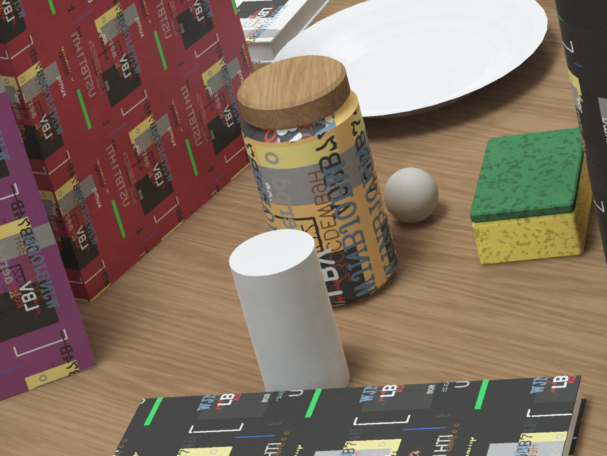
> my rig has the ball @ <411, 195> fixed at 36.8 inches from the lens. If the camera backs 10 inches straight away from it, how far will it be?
46.8 inches
